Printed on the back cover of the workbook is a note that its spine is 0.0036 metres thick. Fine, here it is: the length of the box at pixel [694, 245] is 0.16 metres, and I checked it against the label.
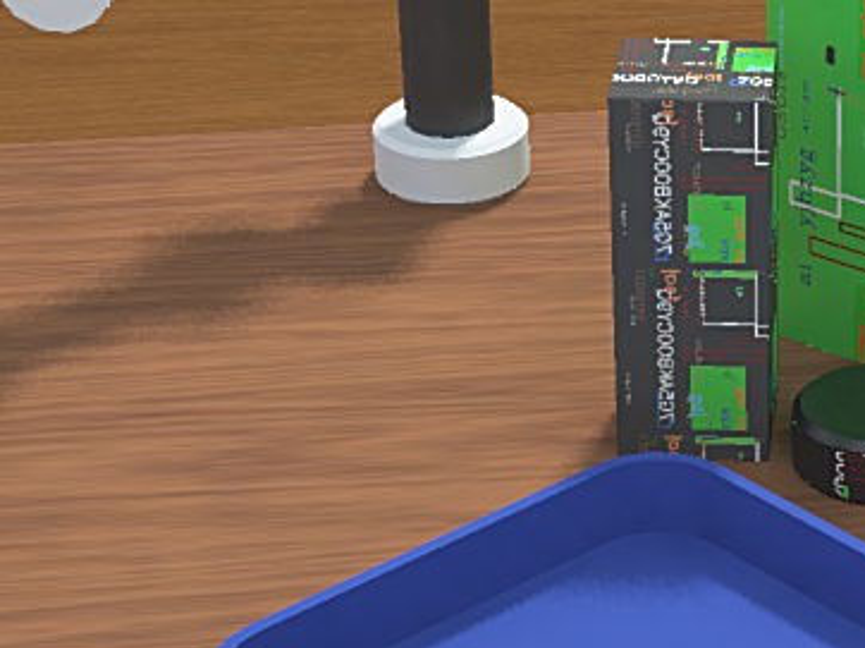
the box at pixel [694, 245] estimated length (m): 0.16
